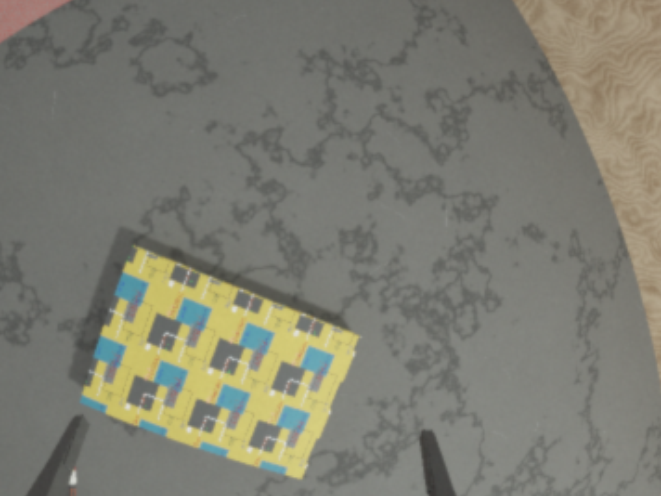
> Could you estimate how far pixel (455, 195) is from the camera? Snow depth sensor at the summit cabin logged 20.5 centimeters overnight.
47.6 centimeters
